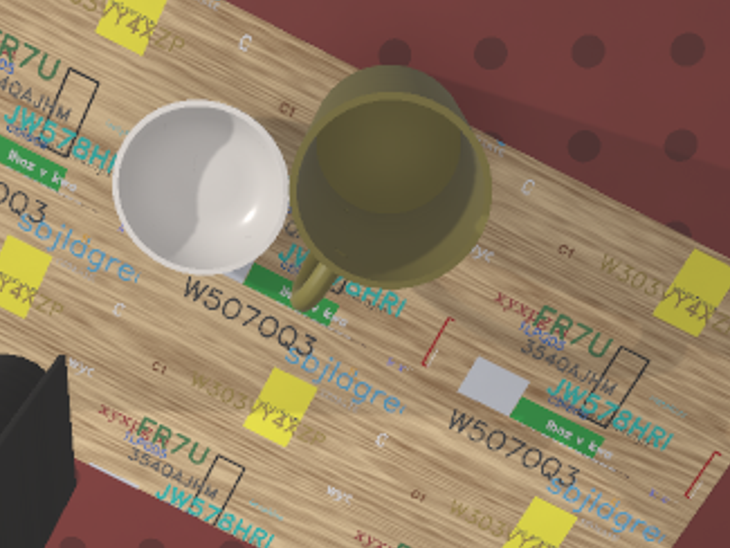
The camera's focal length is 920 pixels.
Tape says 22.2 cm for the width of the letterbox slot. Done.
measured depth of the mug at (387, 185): 46.3 cm.
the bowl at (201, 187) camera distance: 46.5 cm.
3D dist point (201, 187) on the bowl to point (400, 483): 19.7 cm.
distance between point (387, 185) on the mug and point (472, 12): 9.4 cm.
